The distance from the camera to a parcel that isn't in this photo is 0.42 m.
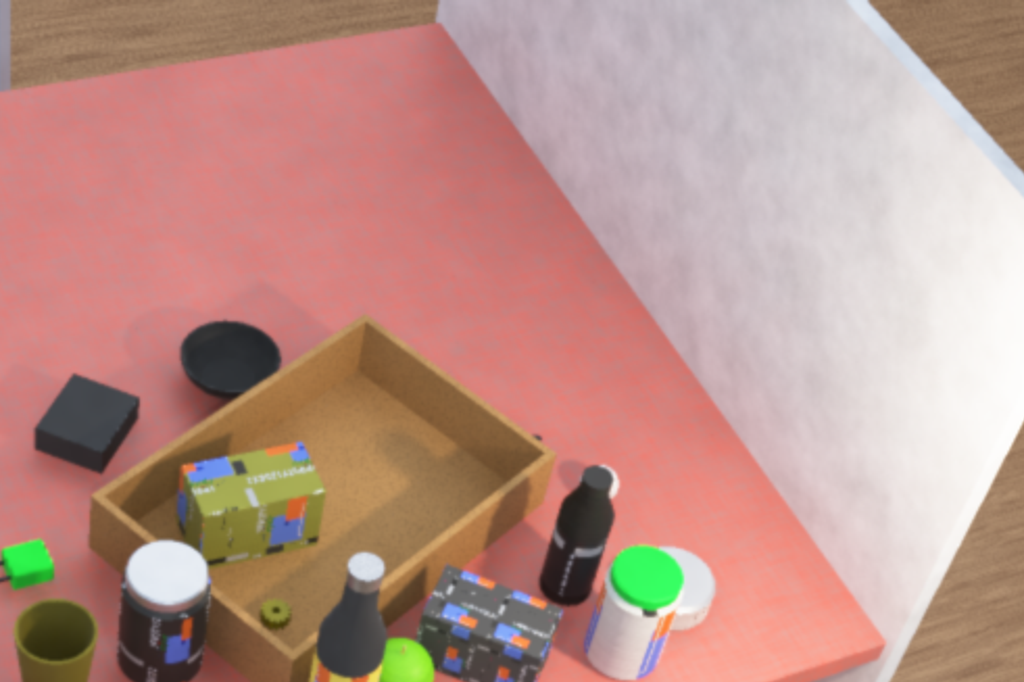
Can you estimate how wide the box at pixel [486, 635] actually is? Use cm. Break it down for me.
Depth: about 195.4 cm
Opposite edges: (423, 610), (548, 658)
Apparent span = sqrt((548 - 423)^2 + (658 - 610)^2) = 134 px
Focal length: about 2130 px
Actual span = depth * apparent span / focal length = 195.4 * 134 / 2130 = 12.3 cm
